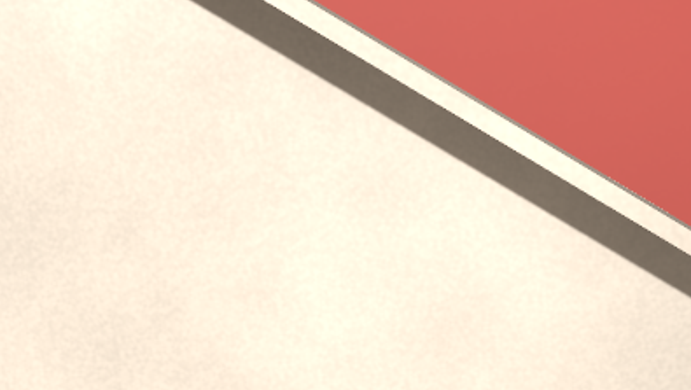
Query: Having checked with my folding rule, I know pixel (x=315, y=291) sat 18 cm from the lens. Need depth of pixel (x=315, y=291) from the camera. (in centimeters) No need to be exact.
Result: 18 cm.
